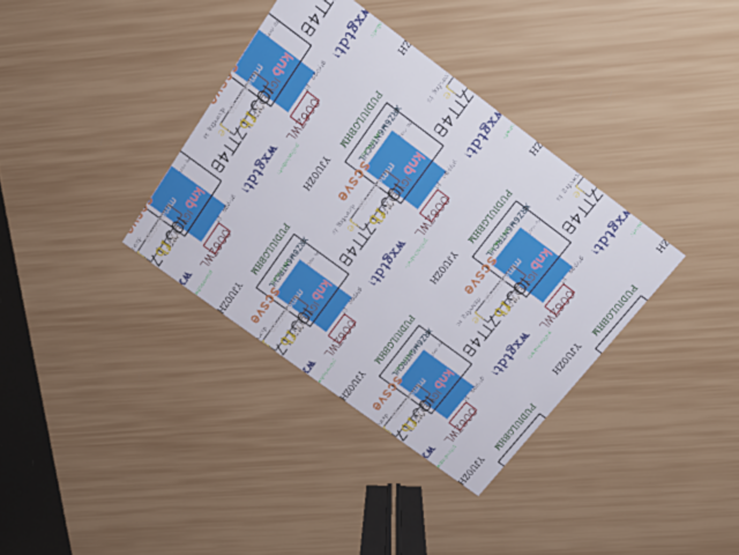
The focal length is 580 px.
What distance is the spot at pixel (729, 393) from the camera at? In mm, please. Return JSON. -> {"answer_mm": 376}
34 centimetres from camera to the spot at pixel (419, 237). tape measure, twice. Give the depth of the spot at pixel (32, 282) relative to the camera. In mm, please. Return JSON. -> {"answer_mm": 361}
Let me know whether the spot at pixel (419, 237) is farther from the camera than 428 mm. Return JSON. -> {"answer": false}
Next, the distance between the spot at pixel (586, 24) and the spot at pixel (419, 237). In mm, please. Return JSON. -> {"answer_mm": 147}
